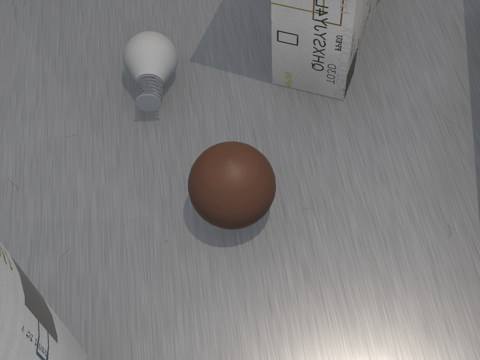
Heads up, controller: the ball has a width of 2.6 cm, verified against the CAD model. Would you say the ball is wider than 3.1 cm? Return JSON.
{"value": false}
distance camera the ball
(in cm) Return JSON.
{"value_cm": 18.5}
